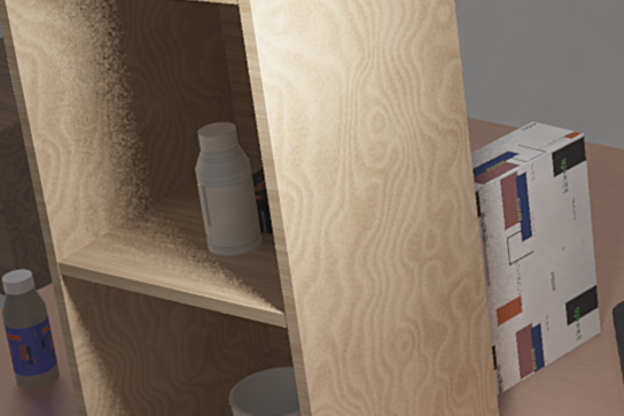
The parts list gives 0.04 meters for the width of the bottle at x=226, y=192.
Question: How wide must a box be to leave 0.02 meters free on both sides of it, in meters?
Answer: 0.08

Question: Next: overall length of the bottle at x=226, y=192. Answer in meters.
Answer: 0.1

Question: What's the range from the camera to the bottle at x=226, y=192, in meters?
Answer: 1.4

